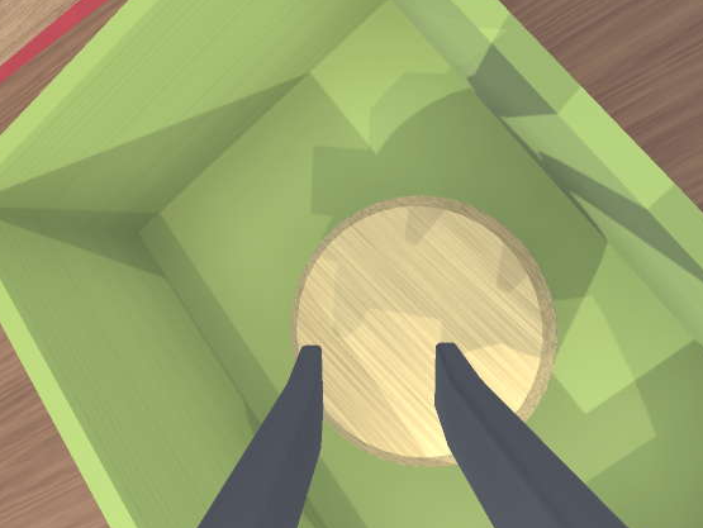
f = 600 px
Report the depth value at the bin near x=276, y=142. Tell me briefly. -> Roughly 9.5 inches from the viewpoint.
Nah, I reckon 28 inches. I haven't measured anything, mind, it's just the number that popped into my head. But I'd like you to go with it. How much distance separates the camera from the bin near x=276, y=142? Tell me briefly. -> About 9.5 inches.
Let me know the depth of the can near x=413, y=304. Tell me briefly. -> About 7.3 inches.
